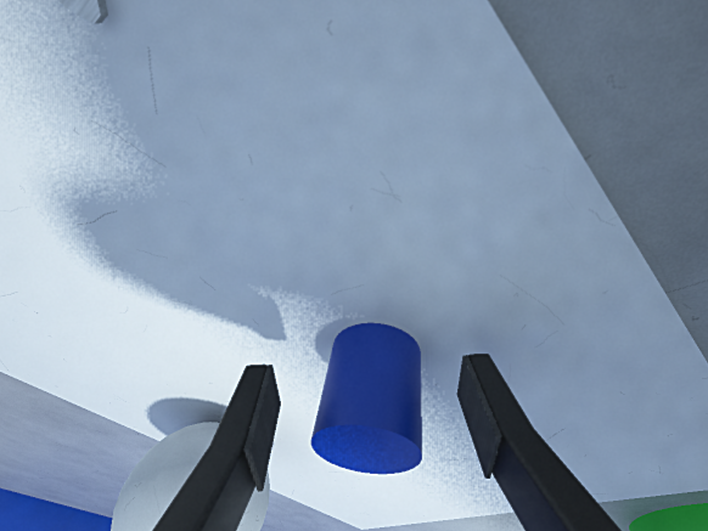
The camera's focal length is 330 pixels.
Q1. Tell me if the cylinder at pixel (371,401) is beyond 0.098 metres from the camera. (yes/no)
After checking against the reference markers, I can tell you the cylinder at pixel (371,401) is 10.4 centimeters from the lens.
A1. Yes.

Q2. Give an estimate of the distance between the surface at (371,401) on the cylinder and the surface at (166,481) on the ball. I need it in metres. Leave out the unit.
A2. 0.118

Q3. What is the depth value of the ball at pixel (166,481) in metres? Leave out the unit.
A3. 0.156

